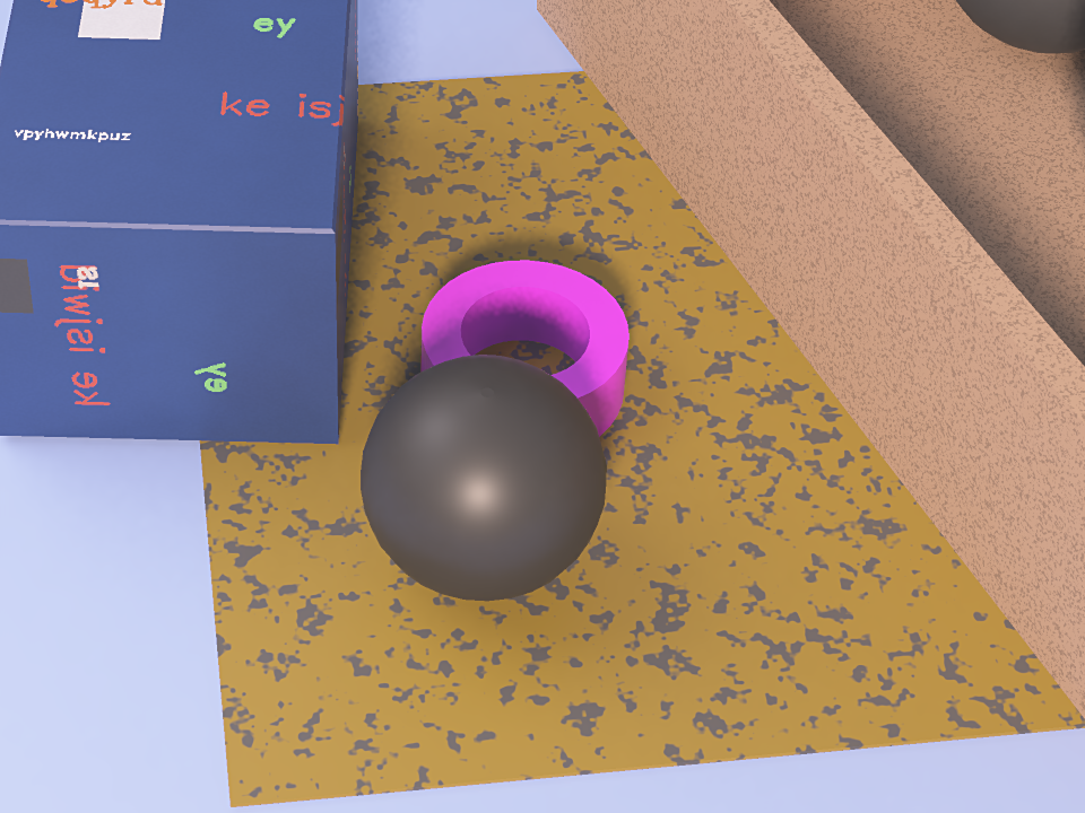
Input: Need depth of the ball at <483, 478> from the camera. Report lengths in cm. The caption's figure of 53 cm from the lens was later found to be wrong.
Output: 62.3 centimetres
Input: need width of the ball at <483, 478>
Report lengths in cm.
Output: 5.6 centimetres
